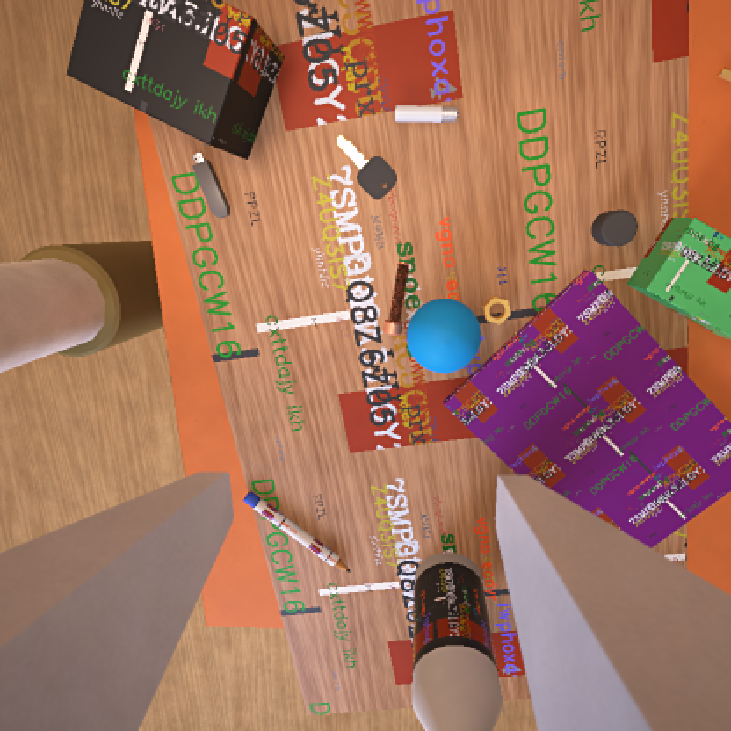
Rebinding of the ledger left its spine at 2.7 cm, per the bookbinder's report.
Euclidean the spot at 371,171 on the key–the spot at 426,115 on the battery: 5.5 cm
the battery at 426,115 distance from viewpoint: 35.1 cm
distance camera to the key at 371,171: 37.2 cm
